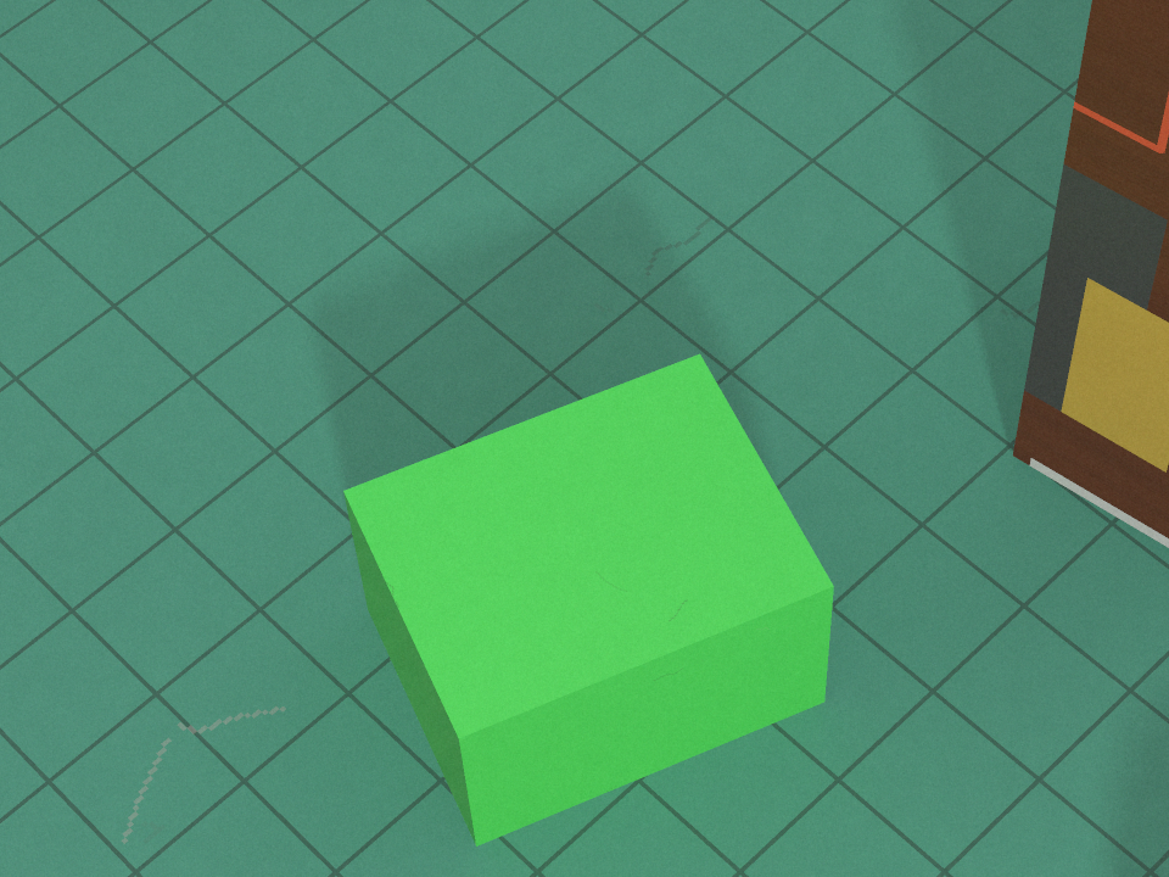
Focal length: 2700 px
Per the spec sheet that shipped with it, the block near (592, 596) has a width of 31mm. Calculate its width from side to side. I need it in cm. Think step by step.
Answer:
True span ≈ 3.1 cm (given)
Answer: 3.1 cm
